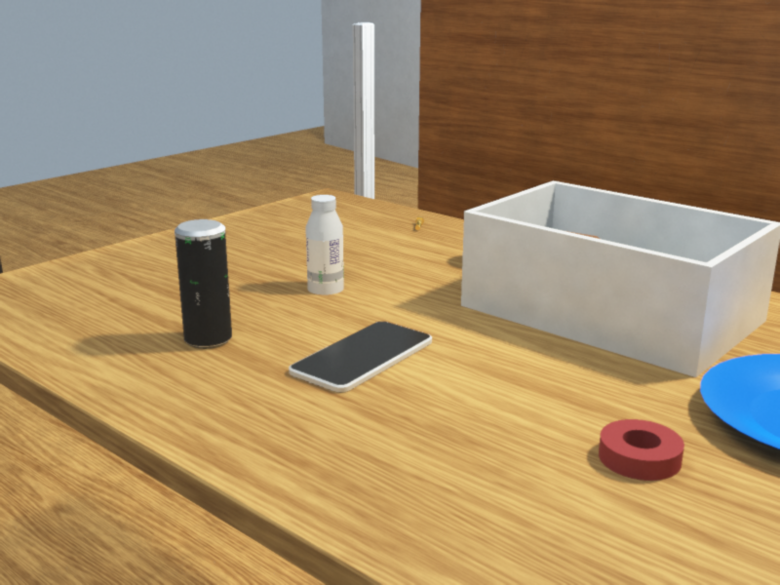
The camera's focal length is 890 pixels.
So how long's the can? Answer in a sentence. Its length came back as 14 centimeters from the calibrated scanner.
It's 14 centimeters long.
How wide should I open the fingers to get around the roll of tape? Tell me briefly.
6.7 centimeters
